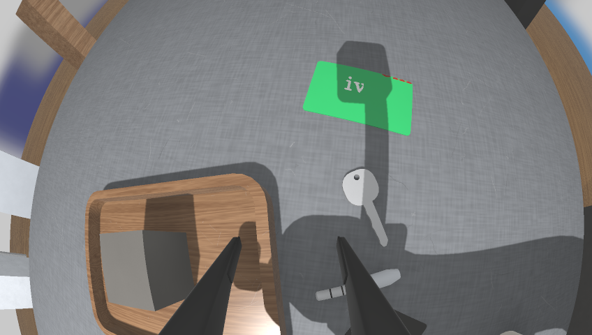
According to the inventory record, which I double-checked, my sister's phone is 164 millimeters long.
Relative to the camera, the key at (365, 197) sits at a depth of 138 millimeters.
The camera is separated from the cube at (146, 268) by 93 millimeters.
